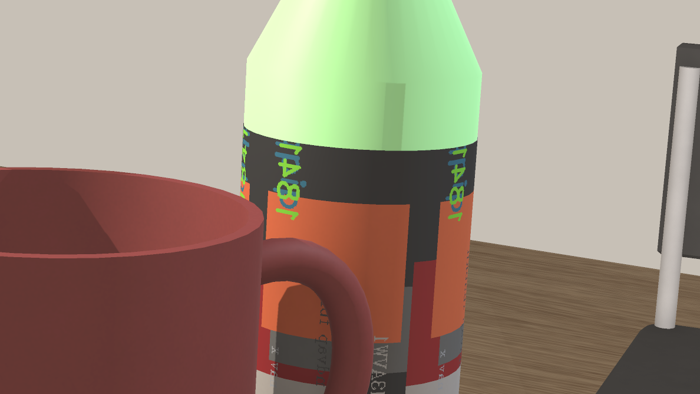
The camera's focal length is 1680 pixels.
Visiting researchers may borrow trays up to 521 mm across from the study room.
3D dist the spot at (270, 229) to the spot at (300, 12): 53 mm.
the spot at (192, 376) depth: 328 mm.
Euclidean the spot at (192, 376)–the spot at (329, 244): 80 mm.
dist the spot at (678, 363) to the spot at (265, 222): 1811 mm.
